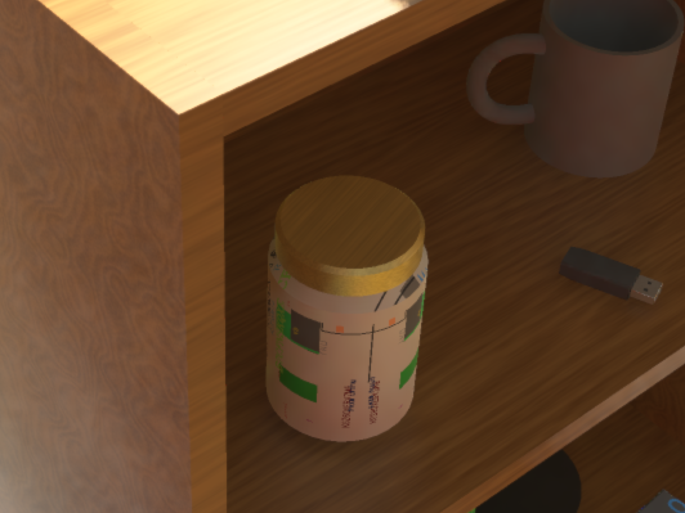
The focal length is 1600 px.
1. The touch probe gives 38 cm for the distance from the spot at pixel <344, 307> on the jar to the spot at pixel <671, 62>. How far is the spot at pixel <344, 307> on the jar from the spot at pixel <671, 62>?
I get 38 cm.
